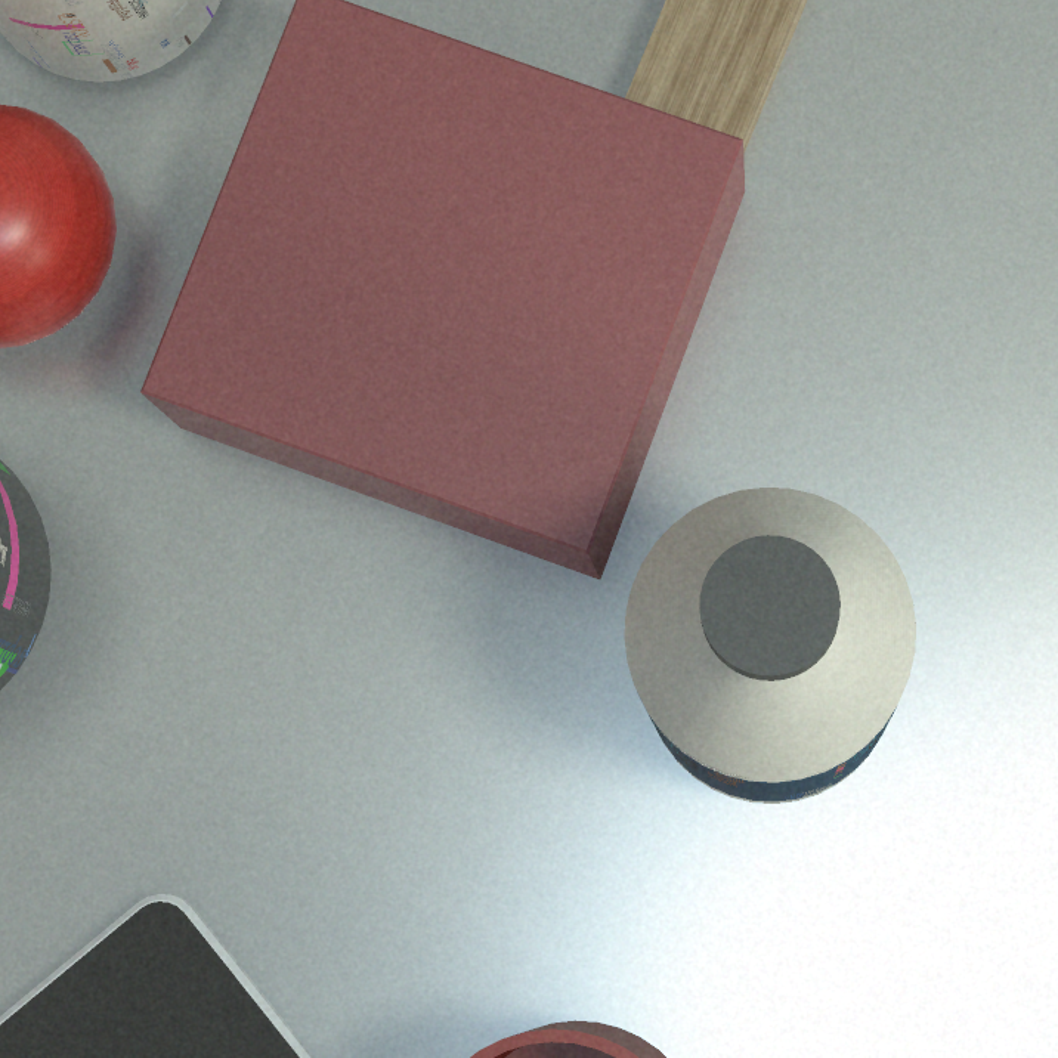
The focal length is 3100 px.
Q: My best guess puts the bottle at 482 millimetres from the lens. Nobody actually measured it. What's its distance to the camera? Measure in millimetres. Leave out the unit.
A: 656
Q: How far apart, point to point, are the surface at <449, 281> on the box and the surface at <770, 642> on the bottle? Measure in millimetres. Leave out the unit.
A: 183
